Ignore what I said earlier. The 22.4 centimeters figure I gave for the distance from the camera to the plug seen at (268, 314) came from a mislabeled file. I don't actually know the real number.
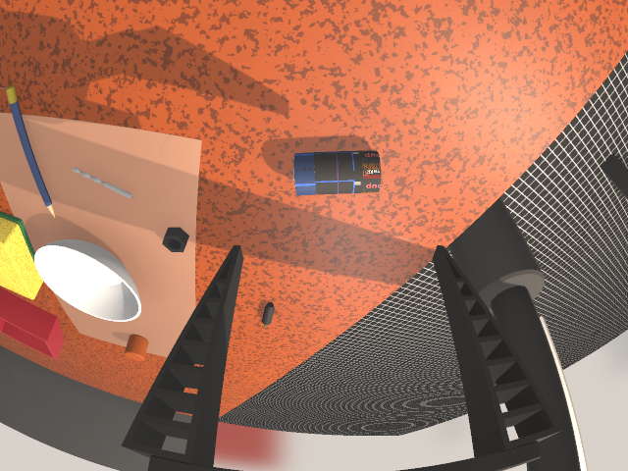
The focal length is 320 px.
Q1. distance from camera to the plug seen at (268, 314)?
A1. 31.5 centimeters

